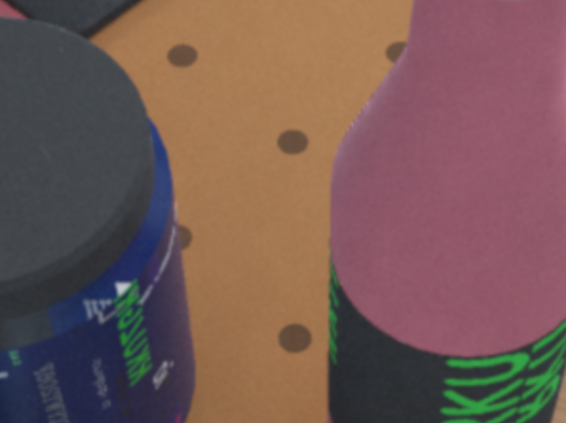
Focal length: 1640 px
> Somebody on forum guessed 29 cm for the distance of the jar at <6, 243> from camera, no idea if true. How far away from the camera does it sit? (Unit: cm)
Its depth is about 36.8 centimeters.
